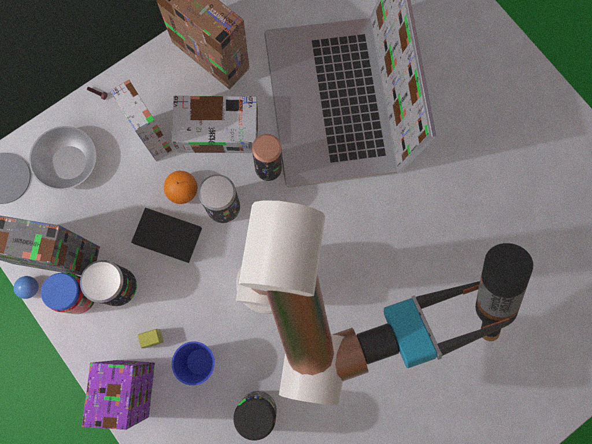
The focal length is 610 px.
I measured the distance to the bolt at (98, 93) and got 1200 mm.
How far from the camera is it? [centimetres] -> 120 centimetres
